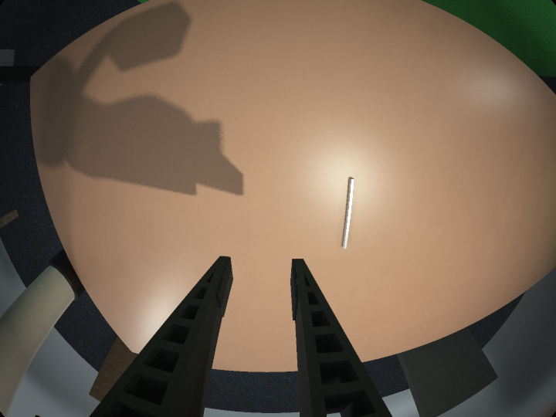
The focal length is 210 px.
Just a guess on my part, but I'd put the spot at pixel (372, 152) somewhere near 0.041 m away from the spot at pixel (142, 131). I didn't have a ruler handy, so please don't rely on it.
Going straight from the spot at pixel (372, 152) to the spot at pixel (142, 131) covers 0.211 m.
